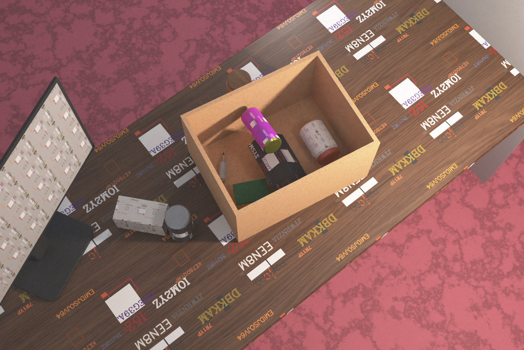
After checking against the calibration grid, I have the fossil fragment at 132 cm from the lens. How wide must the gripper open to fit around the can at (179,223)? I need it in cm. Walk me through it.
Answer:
Distance ≈ 167.4 cm
Opposite edges: (167, 227), (191, 219)
Span in pixels = √((191 - 167)² + (227 - 219)²) = 25 px
Focal length ≈ 670 px
Real span = distance × span in pixels / focal length = 167.4 × 25 / 670 = 6.2 cm
